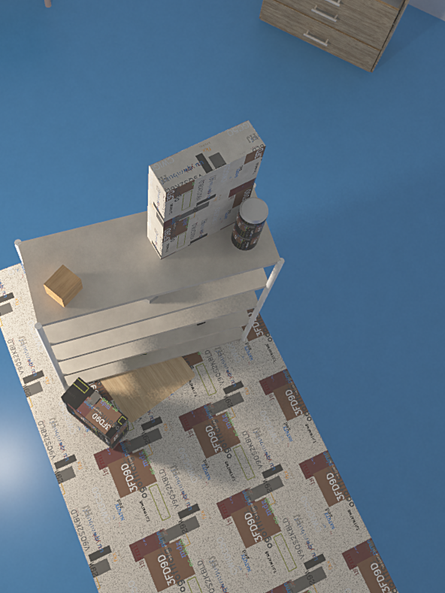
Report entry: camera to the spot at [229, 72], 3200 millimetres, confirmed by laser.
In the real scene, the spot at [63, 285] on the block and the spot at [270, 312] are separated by 1638 millimetres, point to point.
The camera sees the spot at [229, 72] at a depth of 3200 millimetres.
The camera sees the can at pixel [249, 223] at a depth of 1276 millimetres.
